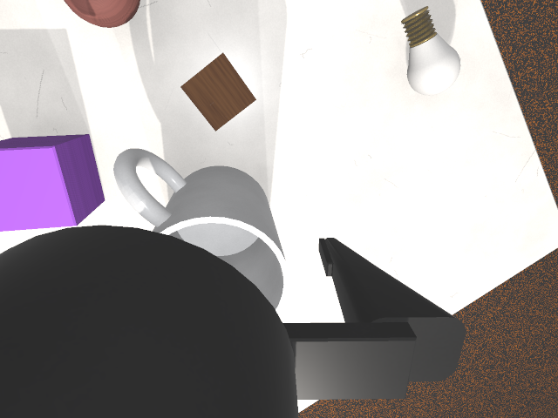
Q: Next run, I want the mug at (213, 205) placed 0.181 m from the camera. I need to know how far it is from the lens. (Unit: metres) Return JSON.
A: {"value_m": 0.155}
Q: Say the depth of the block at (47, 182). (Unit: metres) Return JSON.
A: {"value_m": 0.175}
